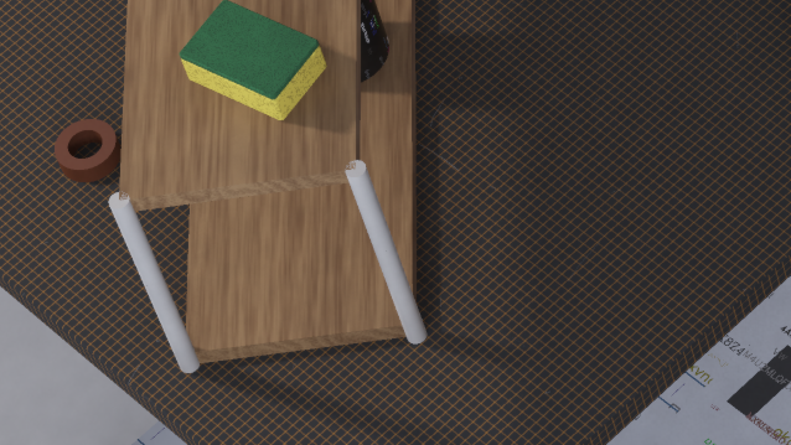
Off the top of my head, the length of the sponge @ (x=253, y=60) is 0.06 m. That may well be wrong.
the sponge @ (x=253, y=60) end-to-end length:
0.11 m
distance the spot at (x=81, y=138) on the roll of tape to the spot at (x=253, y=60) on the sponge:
0.38 m
